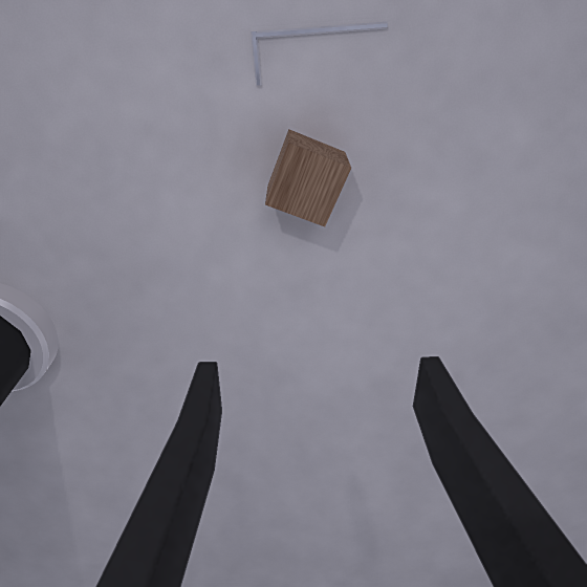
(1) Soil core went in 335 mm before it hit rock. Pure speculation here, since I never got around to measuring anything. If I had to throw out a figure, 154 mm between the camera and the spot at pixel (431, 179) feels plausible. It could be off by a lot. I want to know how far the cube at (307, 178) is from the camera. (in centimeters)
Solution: 28.4 cm
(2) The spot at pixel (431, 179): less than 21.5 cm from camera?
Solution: no
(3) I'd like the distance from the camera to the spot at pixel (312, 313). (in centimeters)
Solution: 37.4 cm
